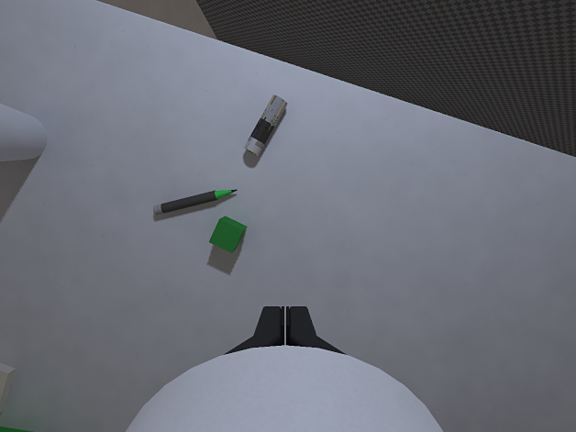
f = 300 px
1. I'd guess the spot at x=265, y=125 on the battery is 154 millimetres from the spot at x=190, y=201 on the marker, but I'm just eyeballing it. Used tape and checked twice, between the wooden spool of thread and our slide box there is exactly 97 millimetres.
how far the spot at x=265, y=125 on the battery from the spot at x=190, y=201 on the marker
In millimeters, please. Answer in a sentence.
It comes to 120 millimetres.
